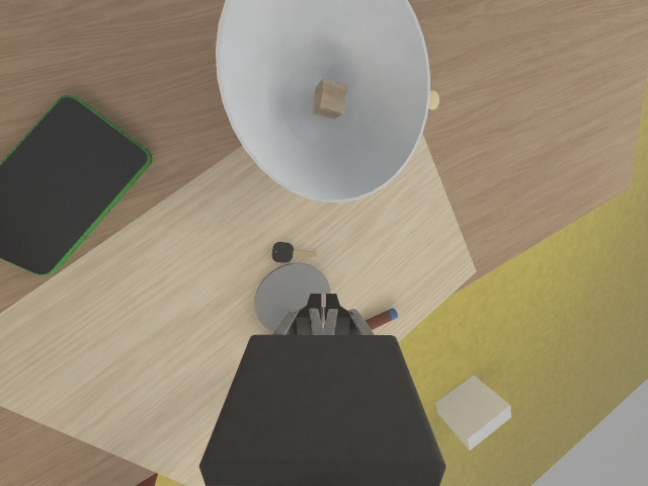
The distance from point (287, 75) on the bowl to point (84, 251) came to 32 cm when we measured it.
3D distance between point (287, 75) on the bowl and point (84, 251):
32 cm
